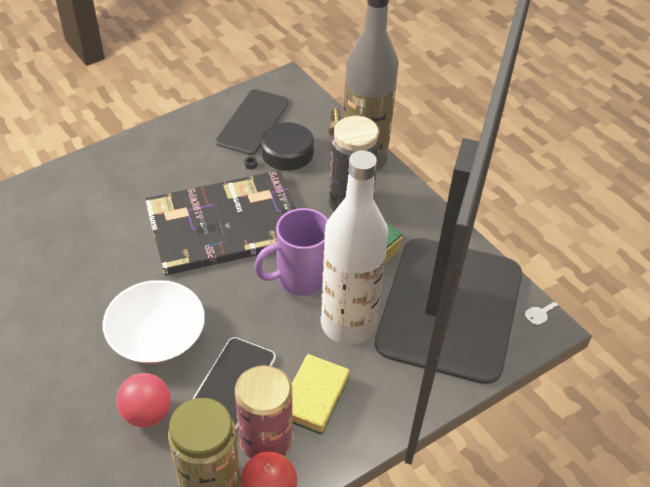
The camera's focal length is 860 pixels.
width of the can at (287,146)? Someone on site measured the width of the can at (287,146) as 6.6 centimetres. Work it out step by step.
Physical size ≈ 6.6 cm (from the question)
So the width is 6.6 cm.
